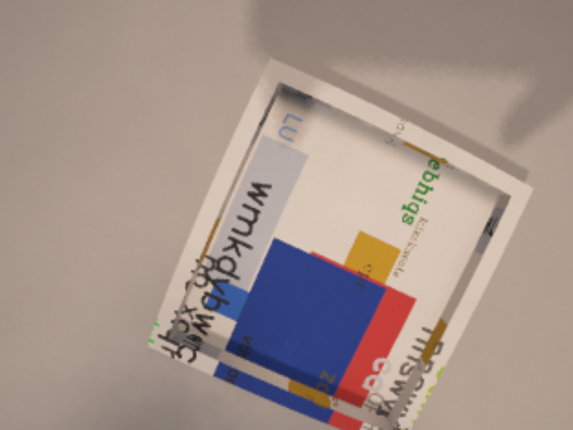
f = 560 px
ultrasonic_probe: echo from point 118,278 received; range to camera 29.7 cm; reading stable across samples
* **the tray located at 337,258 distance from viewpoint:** 28.7 cm.
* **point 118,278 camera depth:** 29.7 cm.
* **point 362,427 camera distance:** 27.5 cm.
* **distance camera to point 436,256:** 28.4 cm.
